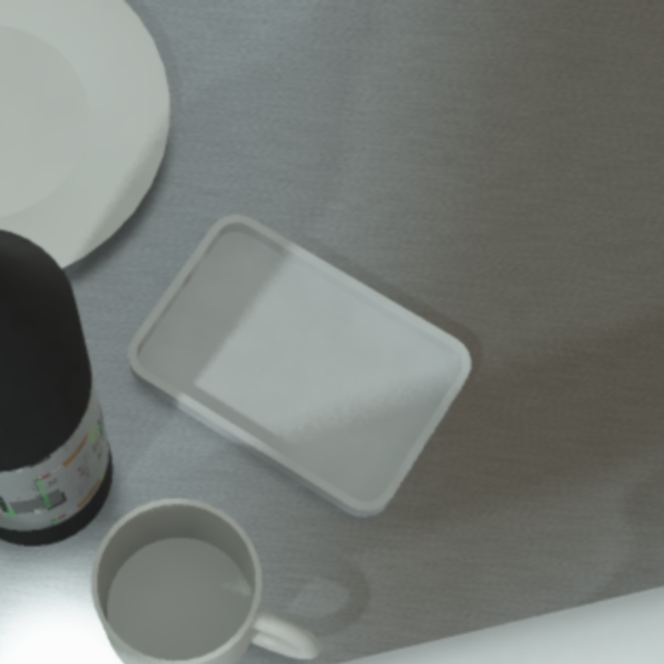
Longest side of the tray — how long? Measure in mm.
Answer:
171 millimetres
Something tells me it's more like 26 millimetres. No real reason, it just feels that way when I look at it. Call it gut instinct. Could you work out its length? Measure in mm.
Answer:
171 millimetres
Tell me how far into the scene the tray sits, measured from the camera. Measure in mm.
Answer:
864 millimetres
